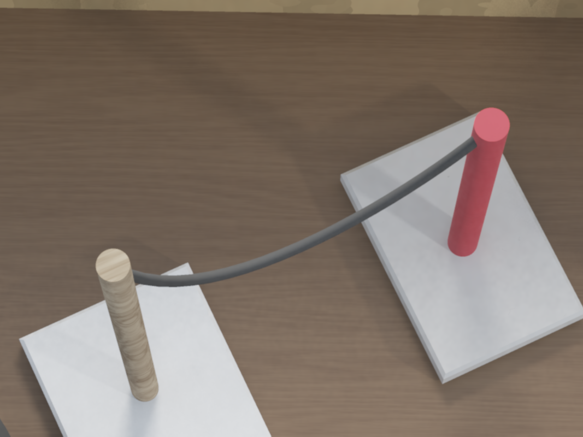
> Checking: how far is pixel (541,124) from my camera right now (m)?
1.34 m.
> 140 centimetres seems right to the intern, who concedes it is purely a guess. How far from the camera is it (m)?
1.34 m.
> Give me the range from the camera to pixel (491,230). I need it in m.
1.31 m.
